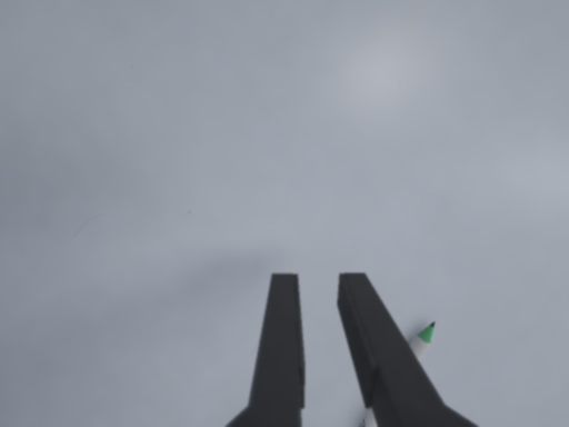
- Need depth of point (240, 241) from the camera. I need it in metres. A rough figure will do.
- 0.12 metres
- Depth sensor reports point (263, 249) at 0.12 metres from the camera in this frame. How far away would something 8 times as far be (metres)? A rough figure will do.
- 0.96 metres
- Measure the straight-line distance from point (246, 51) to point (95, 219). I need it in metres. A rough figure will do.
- 0.09 metres
